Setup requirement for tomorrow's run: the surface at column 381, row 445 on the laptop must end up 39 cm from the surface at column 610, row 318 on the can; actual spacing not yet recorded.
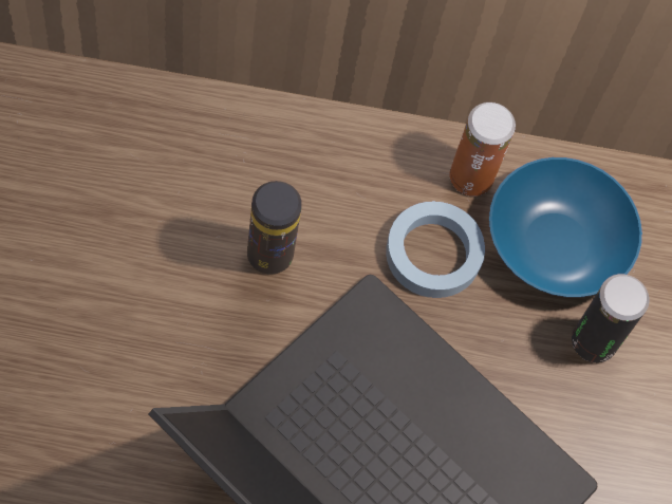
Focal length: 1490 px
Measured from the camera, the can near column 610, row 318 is 156 cm away.
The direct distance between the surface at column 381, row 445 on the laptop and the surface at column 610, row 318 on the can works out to 28 cm.
